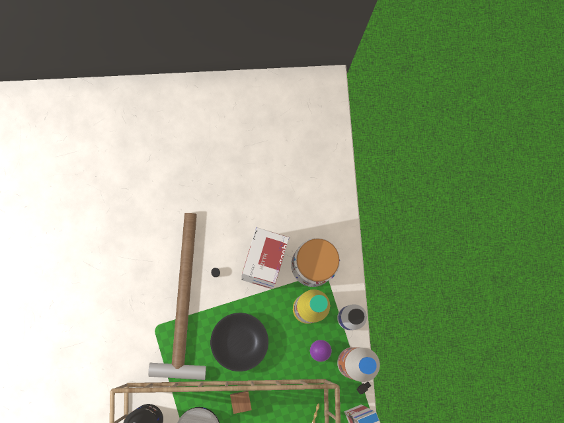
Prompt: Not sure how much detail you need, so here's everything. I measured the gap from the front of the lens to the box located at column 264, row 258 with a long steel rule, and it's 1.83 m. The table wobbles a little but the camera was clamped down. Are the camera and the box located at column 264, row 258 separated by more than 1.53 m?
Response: Yes

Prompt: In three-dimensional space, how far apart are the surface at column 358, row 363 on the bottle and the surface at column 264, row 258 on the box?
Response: 0.32 m

